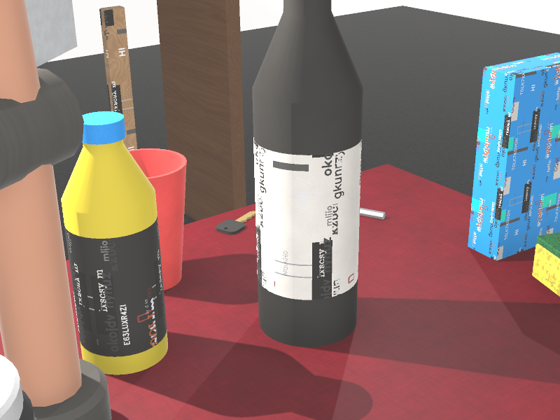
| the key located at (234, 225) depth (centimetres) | 79 |
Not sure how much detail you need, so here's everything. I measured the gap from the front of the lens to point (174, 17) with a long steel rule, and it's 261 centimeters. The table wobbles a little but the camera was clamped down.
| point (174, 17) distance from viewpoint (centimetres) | 261 |
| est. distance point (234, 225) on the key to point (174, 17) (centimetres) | 195 |
